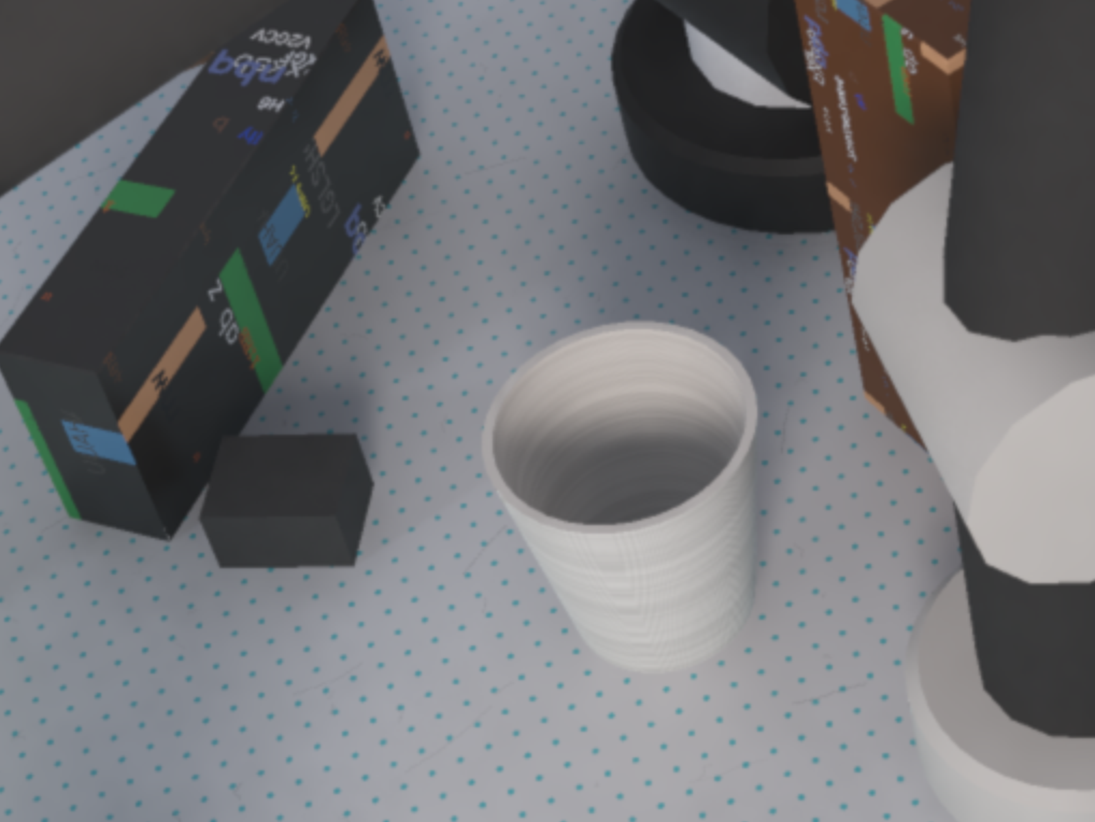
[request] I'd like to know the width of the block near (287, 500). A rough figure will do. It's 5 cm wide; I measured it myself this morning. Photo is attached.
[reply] 5 cm
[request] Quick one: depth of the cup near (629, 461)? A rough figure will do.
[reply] 86 cm
